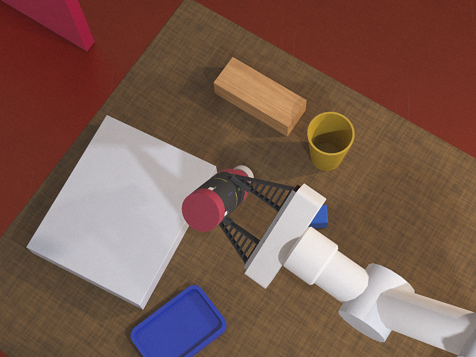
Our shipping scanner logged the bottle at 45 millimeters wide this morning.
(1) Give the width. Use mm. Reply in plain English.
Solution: 45 millimeters wide.
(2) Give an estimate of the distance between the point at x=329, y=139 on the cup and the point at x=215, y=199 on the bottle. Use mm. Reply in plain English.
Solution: 351 millimeters
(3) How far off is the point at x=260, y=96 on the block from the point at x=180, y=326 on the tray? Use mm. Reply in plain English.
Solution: 354 millimeters
